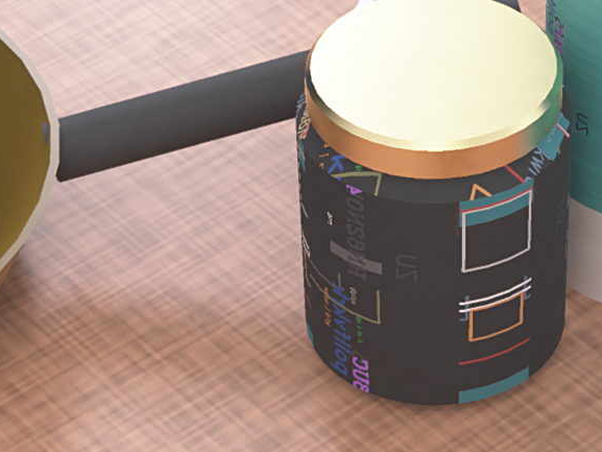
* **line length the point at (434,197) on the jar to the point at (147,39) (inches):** 10
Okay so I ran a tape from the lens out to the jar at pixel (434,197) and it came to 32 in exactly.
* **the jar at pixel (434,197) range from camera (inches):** 32
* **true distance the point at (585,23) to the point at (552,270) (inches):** 3
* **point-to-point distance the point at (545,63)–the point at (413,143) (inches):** 2
